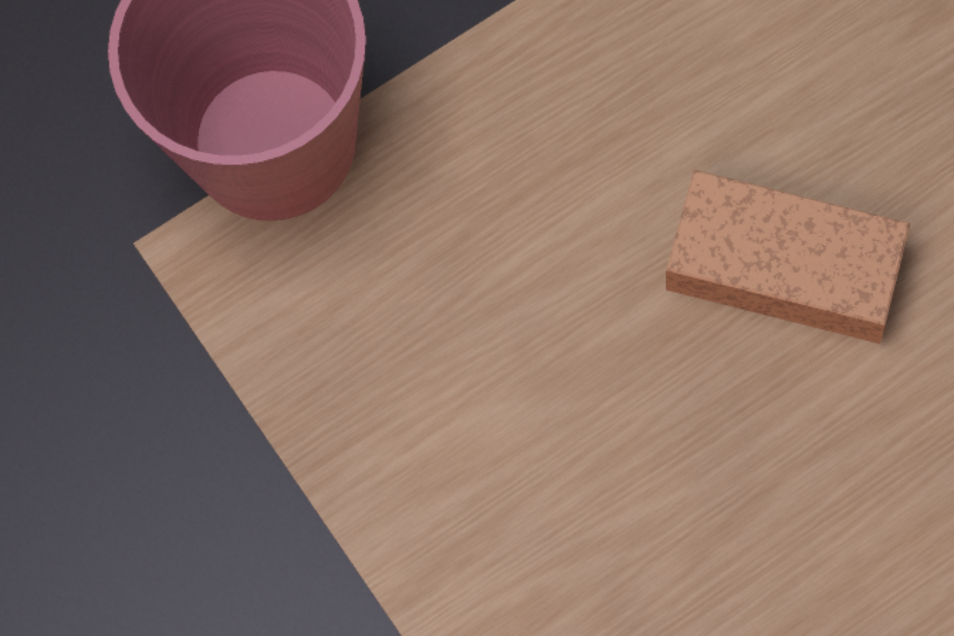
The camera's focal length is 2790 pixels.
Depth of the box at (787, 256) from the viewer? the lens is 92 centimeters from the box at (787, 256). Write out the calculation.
Depth = 92.0 cm (your figure)
No estimate is needed, so the answer is 92.0 cm.
